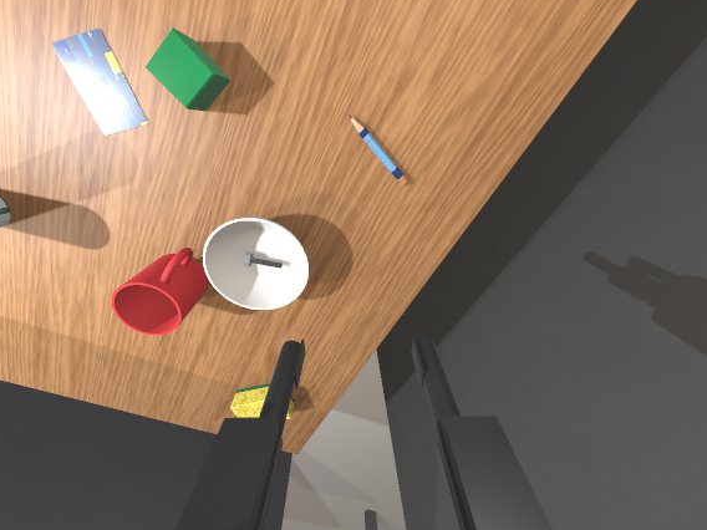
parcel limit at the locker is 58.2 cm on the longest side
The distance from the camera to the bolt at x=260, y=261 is 36.8 cm.
